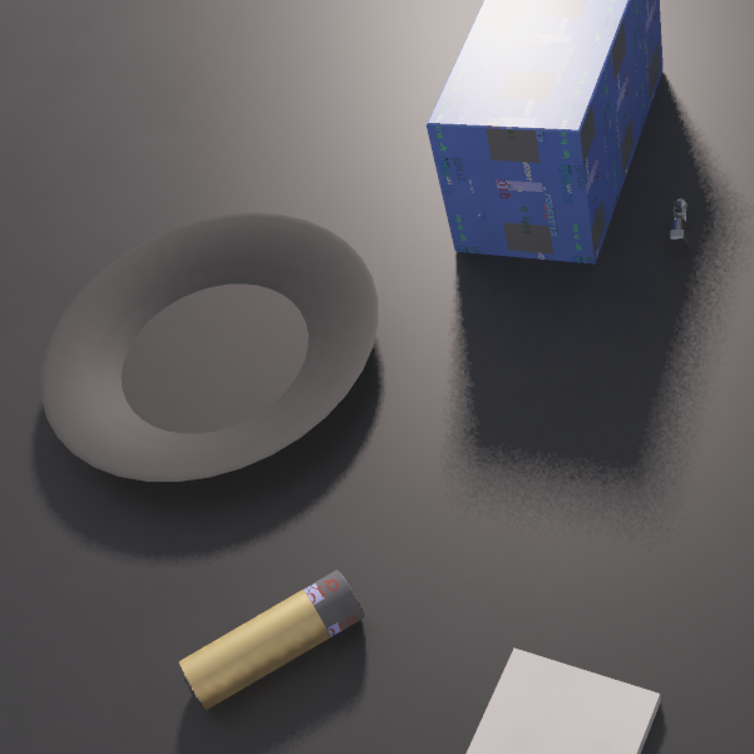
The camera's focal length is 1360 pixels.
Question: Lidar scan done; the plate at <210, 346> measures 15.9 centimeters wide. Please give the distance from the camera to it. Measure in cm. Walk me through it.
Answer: Real size ≈ 15.9 cm, as given
Opposite edges: (46, 417), (371, 277)
Size in pixels = √((371 − 46)² + (417 − 277)²) = 354 px
Distance = focal length × real size ÷ size in pixels = 1360 × 15.9 ÷ 354 = 61.1 cm
